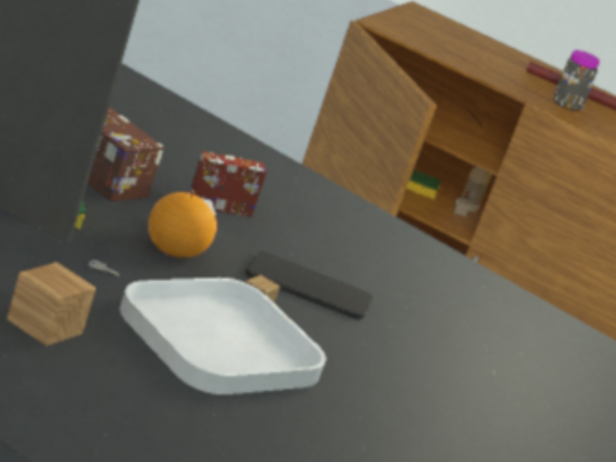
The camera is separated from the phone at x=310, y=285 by 2.32 metres.
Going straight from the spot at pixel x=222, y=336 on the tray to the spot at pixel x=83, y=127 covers 0.31 metres.
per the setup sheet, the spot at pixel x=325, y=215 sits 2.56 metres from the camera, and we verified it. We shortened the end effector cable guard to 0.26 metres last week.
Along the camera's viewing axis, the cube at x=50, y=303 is 1.98 metres out.
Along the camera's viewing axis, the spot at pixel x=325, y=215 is 2.56 metres out.
